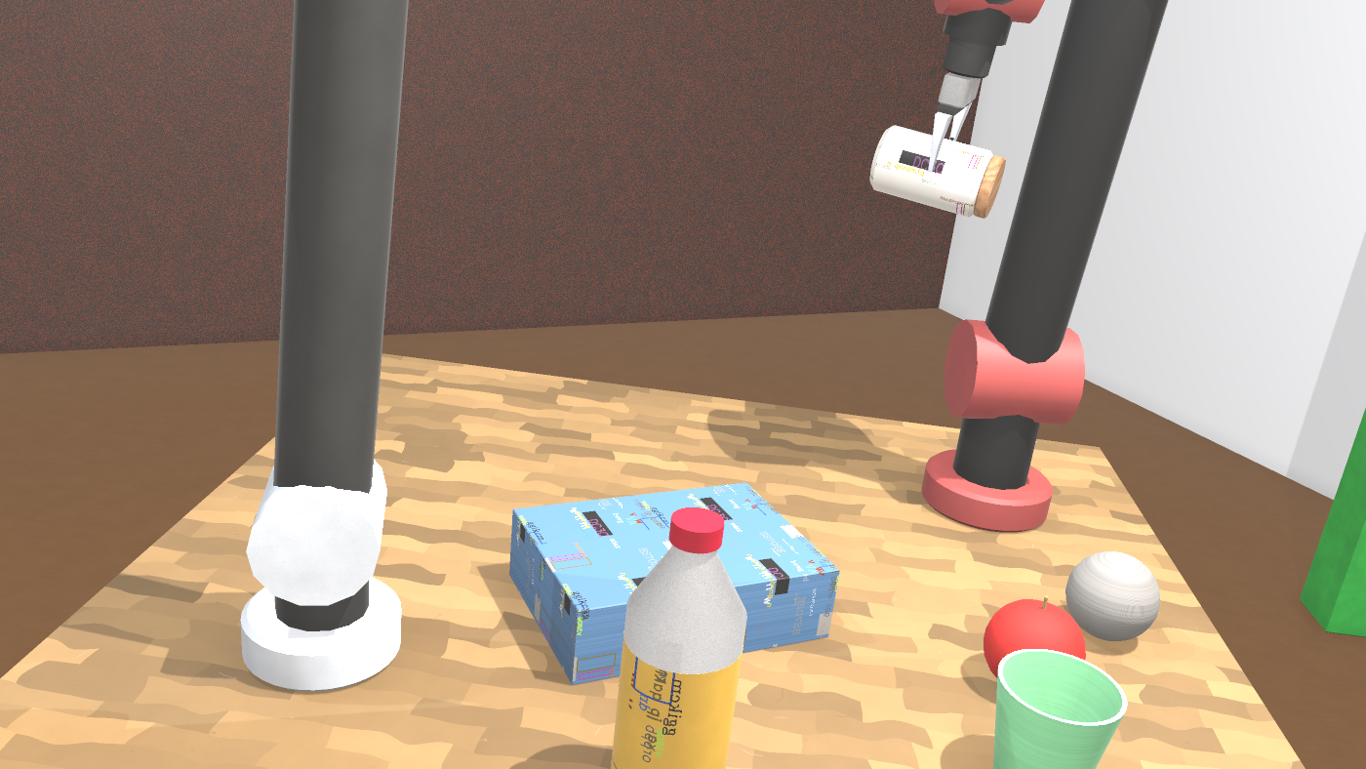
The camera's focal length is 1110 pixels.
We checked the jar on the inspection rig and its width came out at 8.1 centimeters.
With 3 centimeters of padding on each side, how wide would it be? 14.1 centimeters
